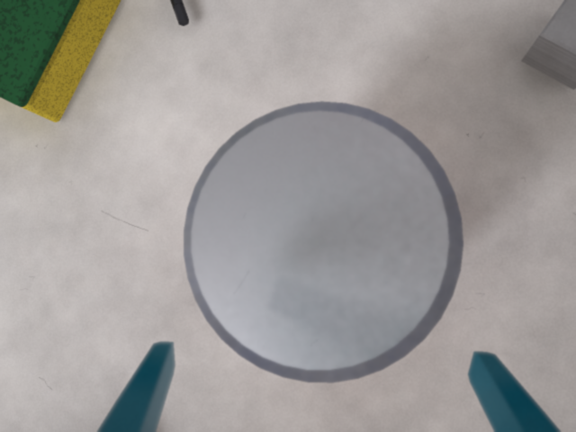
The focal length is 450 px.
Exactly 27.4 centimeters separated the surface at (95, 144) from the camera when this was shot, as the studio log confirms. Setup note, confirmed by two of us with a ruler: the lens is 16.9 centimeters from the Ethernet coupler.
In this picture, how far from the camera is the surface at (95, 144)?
27.4 centimeters.
